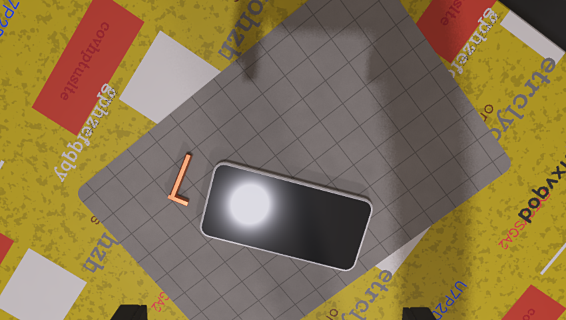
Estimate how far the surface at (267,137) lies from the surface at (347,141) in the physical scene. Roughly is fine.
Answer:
Approximately 3 in.
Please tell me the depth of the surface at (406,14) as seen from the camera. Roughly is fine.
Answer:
Approximately 15 in.
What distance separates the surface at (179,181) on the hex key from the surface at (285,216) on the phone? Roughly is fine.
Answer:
The distance is about 4 in.
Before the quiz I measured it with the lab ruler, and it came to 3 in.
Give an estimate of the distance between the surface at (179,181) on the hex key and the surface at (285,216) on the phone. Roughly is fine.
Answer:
3 in
